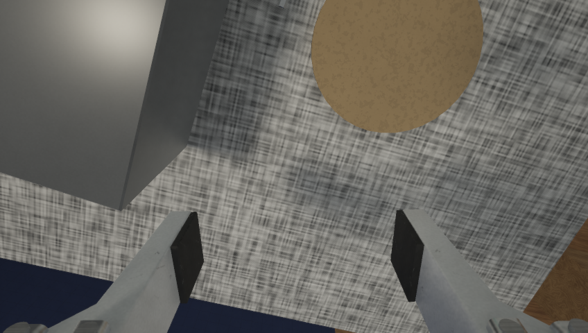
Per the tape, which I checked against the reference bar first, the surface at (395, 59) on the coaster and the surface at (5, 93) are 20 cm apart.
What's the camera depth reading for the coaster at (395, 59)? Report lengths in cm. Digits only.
20.9
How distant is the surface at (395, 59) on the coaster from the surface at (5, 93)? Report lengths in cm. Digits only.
20
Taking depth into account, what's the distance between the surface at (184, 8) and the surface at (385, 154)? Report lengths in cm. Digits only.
16.3
